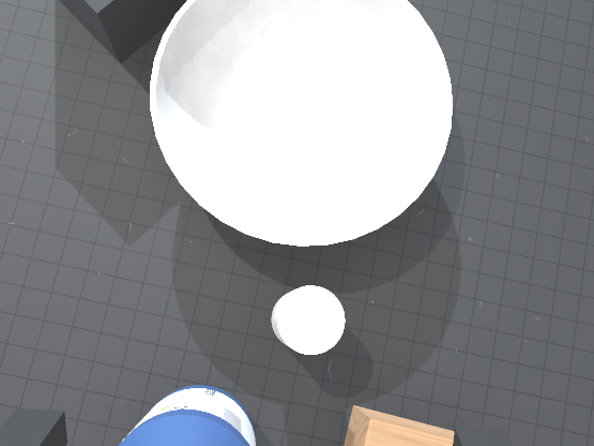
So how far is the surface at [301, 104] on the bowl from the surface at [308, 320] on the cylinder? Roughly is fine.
about 0.13 metres
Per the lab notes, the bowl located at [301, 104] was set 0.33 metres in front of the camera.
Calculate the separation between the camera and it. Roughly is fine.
0.33 metres
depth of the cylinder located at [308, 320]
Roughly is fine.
about 0.27 metres
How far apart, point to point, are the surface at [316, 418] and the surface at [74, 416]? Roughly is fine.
about 0.13 metres
